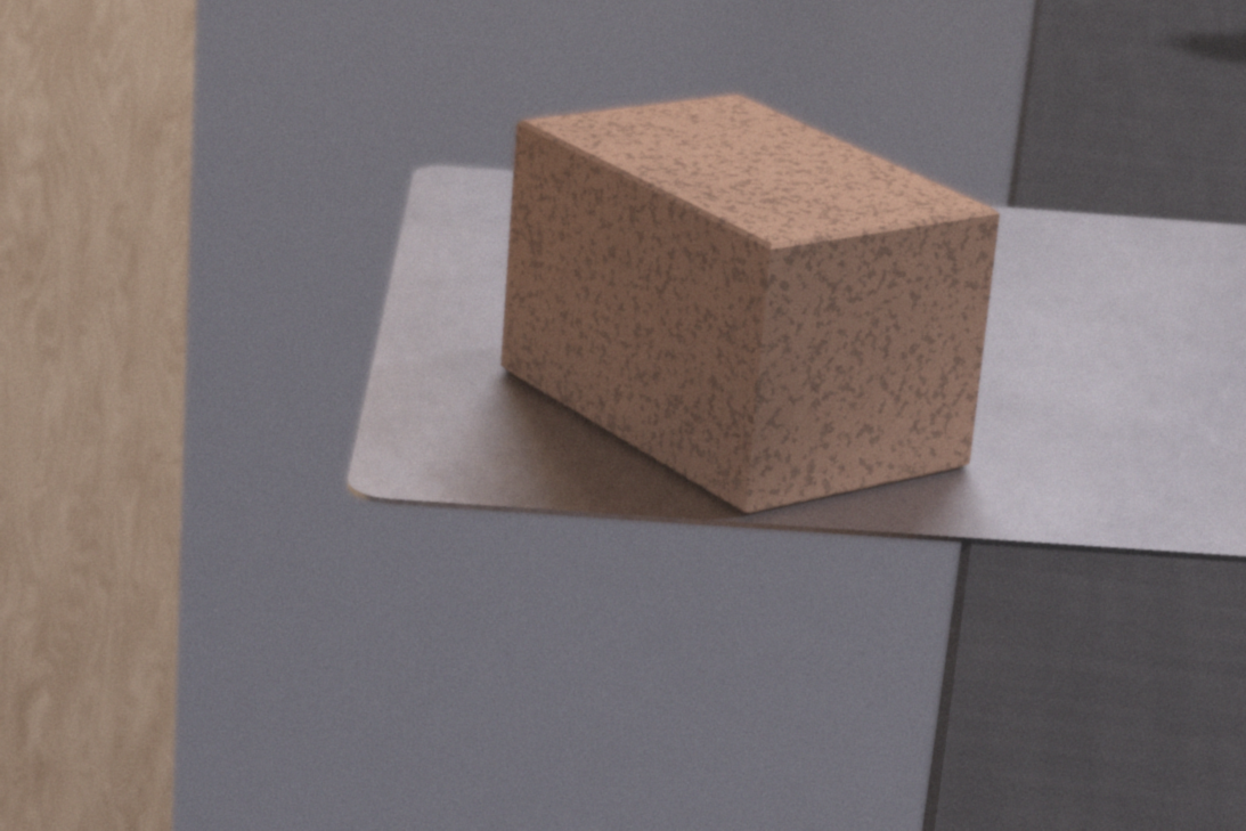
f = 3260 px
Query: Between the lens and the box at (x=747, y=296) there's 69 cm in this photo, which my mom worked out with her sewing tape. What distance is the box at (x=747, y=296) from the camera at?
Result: 69 cm.
